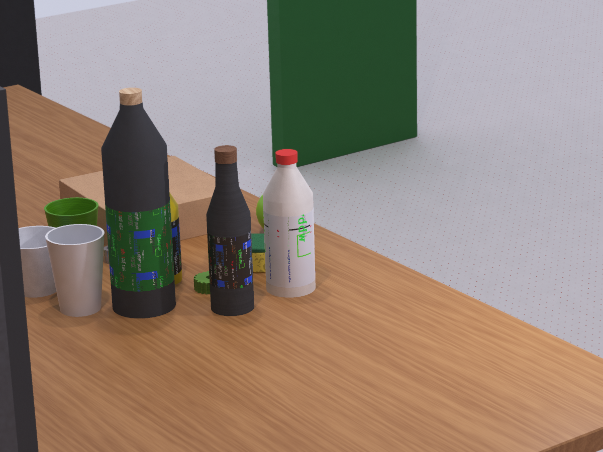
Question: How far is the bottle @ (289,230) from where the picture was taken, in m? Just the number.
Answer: 2.47

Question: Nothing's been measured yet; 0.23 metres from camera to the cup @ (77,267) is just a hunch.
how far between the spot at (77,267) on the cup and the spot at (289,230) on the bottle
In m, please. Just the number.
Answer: 0.29

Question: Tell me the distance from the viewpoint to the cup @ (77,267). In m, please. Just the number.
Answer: 2.43

